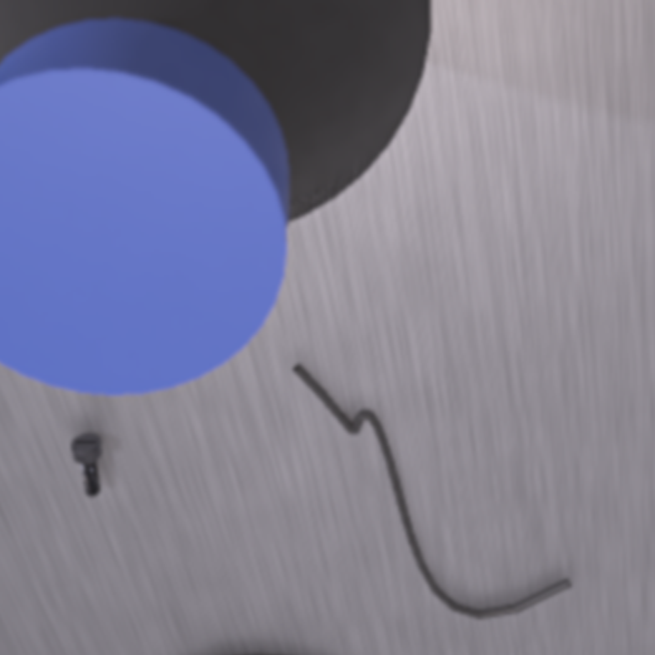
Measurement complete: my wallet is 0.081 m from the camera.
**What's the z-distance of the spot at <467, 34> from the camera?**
0.265 m

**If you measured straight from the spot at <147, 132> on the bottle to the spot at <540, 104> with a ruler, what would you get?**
0.233 m

